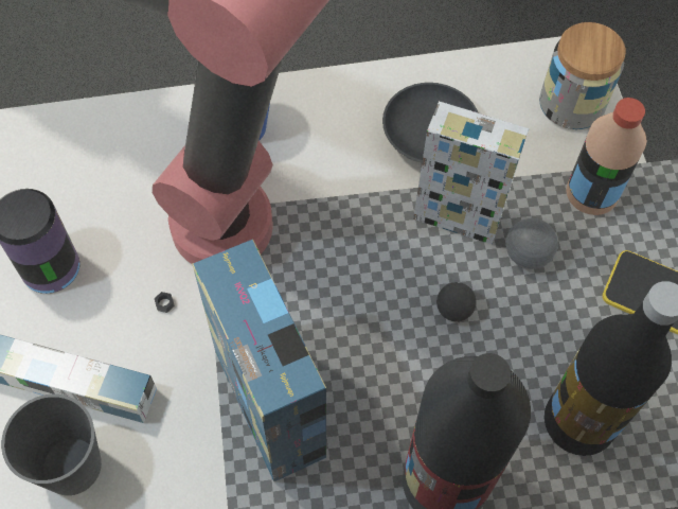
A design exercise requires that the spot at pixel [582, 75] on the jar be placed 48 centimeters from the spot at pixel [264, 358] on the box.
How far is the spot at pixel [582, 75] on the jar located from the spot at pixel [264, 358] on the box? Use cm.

I get 52.3 cm.

